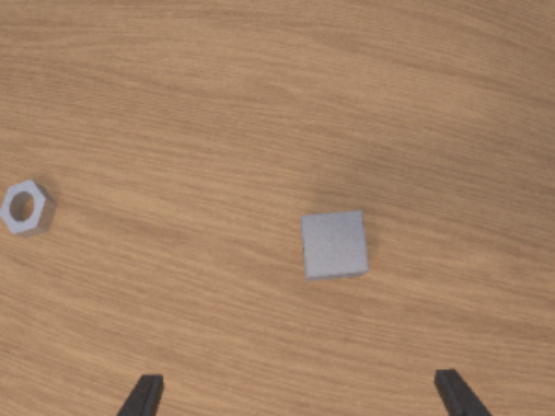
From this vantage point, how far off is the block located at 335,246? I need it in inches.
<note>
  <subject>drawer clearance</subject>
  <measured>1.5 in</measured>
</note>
11.5 in.
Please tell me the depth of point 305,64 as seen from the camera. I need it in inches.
14.3 in.
